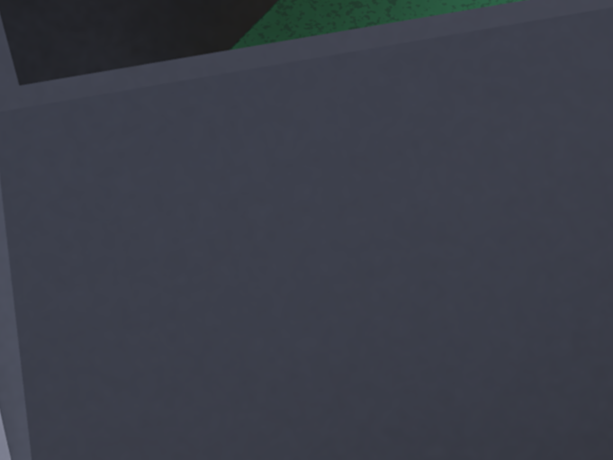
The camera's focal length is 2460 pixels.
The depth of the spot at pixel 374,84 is 47.8 cm.
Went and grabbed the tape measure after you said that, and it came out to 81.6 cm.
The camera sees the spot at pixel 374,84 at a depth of 81.6 cm.
